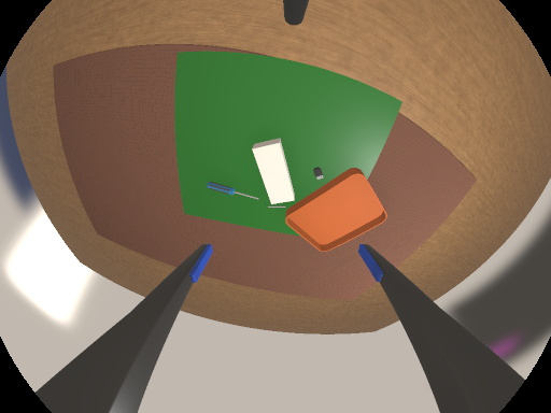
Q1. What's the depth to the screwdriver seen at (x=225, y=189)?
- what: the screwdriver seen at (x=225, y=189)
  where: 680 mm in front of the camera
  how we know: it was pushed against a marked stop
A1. 680 mm.

